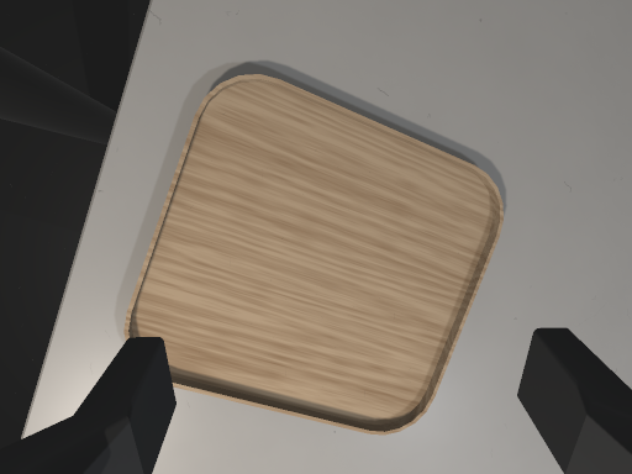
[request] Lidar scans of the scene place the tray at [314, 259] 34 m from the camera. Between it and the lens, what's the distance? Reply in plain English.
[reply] It looks closer to 33.9 centimetres, so I'd double-check that 34 m.
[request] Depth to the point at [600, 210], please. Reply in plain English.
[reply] The point at [600, 210] sits about 39 centimetres away.
